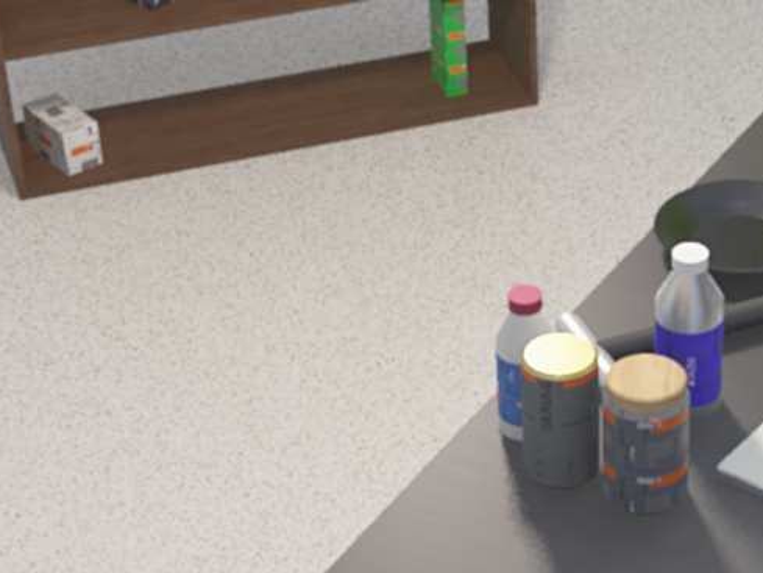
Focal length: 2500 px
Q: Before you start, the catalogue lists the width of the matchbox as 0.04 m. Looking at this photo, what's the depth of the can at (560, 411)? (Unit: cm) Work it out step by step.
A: Actual span: about 6.3 cm
Endpoints: (522, 412), (597, 411)
Span in pixels = sqrt((597 - 522)^2 + (412 - 411)^2) = 75 px
Distance from the camera = focal length * actual span / span in pixels = 2500 * 6.3 / 75 = 210.0 cm
